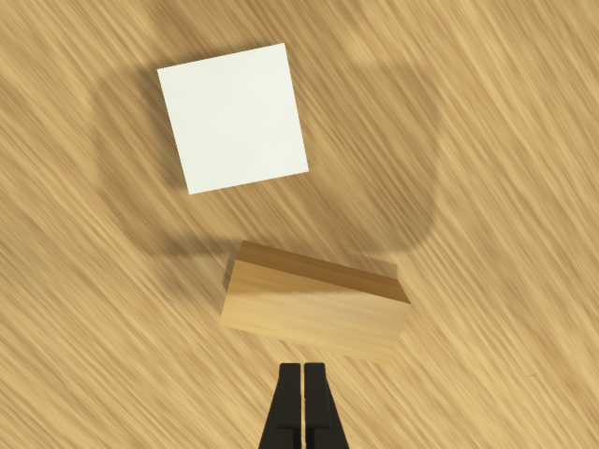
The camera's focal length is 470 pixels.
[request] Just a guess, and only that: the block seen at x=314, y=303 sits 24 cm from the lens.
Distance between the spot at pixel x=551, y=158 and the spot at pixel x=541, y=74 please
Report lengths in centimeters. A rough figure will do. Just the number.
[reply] 4
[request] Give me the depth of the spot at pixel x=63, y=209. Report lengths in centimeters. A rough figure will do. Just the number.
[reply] 23
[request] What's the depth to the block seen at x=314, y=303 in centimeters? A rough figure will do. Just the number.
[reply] 21
